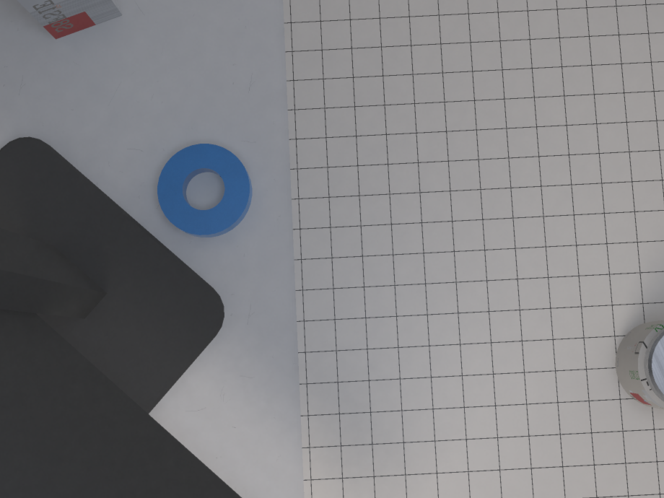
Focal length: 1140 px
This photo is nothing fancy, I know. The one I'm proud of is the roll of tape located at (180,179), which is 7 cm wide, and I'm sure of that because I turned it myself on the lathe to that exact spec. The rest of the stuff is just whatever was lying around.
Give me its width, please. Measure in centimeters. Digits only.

7

